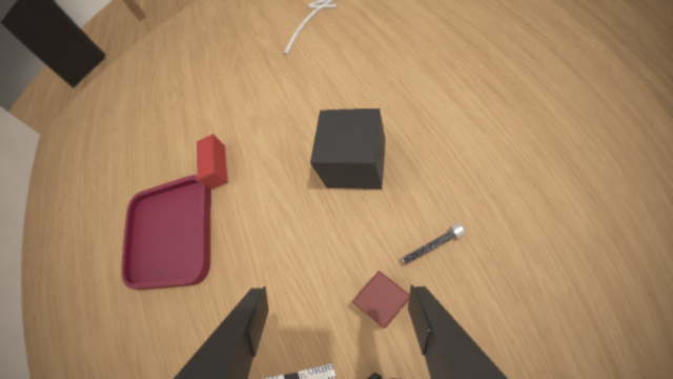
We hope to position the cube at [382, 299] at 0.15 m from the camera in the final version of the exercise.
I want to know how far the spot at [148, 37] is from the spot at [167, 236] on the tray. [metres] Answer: about 0.505 m
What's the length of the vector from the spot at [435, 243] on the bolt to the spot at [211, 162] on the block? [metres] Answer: about 0.23 m
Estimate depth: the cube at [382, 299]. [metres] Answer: about 0.212 m
